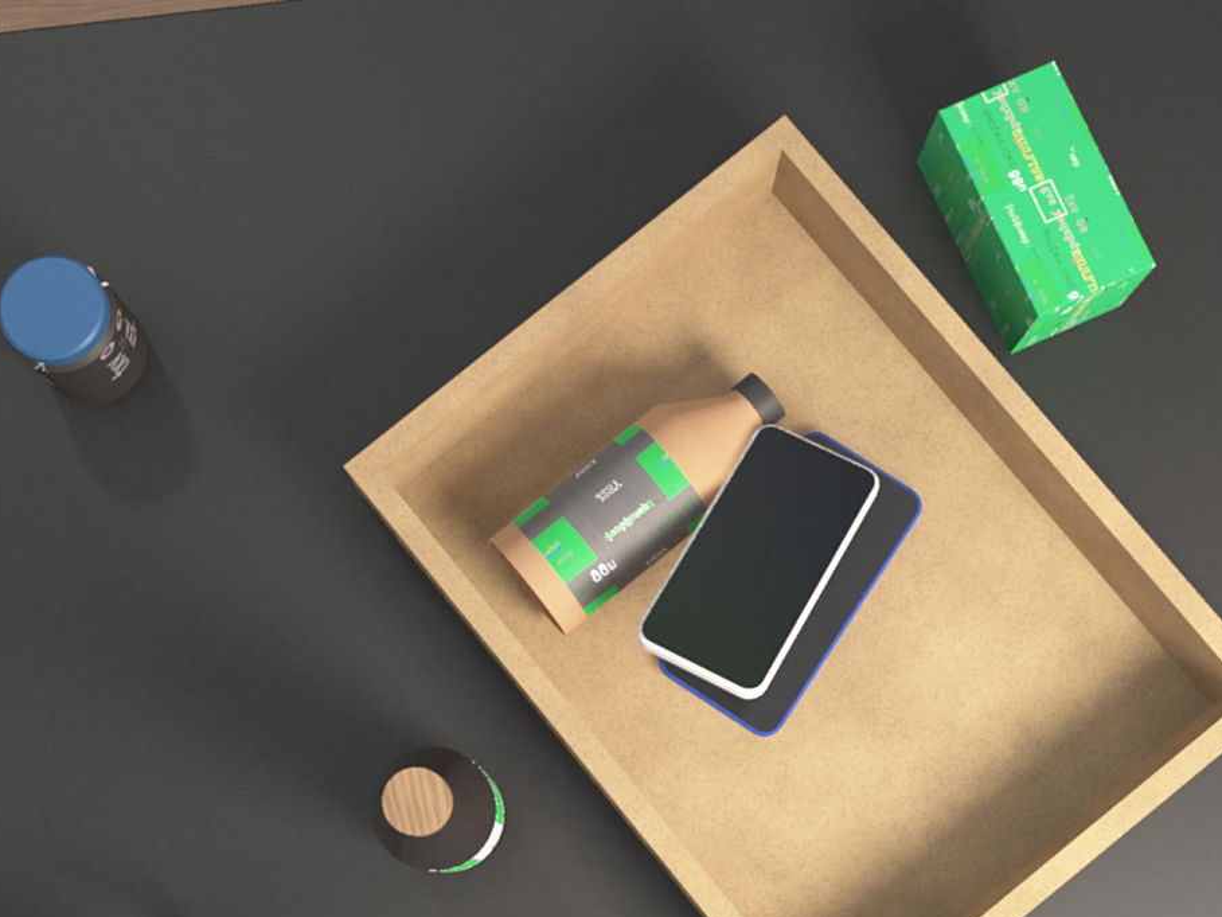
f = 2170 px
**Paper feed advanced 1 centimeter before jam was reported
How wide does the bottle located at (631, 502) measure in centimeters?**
6 centimeters

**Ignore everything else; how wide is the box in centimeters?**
9 centimeters

